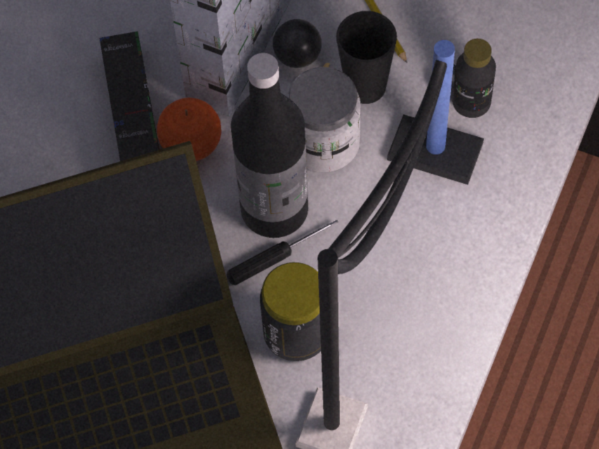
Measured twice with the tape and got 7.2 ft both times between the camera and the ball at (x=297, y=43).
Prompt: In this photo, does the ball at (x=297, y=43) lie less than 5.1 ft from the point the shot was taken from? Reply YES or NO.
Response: NO.

